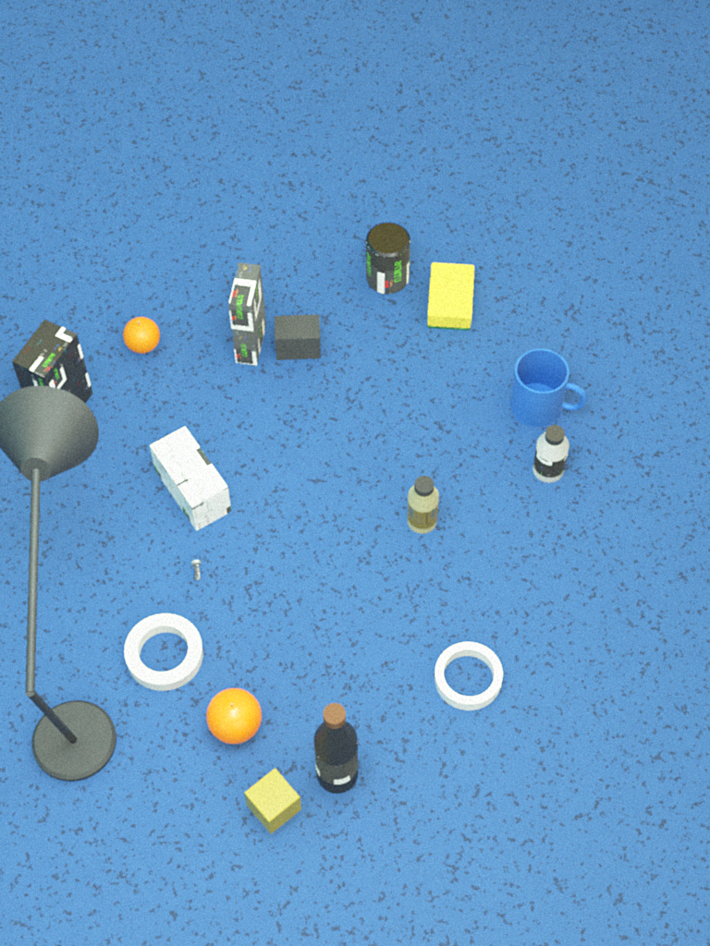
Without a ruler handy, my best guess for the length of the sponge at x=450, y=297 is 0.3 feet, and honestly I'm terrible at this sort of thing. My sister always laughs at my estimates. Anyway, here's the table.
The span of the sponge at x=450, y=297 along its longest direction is 0.4 feet.
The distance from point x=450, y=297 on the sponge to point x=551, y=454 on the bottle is 1.2 feet.
